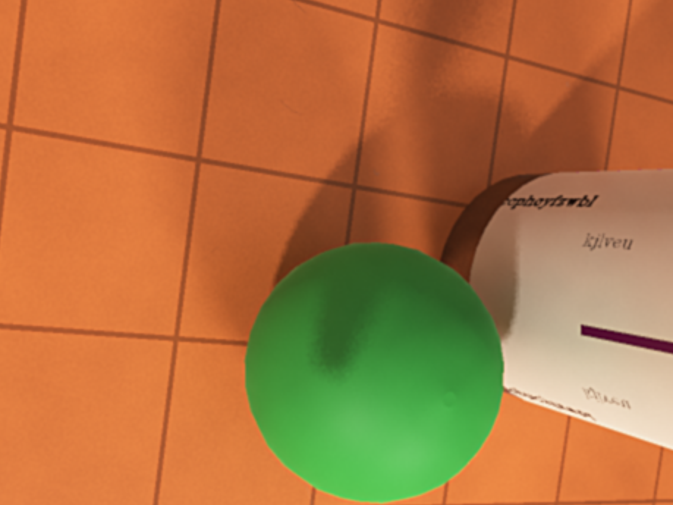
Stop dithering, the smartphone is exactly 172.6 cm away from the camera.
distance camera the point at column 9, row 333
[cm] Approx. 17.9 cm.
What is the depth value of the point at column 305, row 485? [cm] Approx. 21.8 cm.
